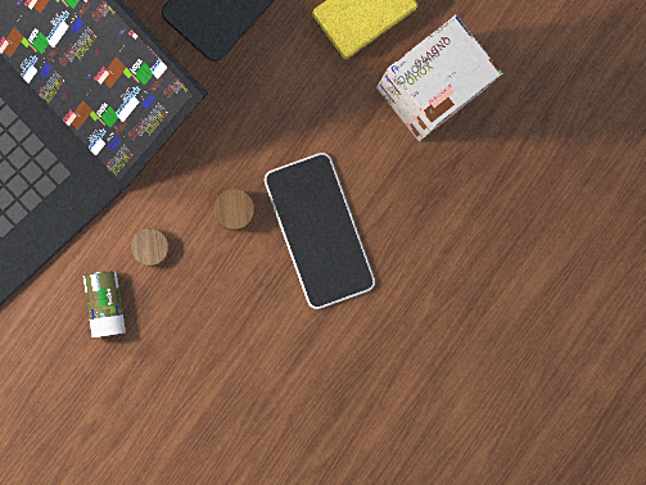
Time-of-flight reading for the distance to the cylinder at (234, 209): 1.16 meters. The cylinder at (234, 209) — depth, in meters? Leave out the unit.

1.16

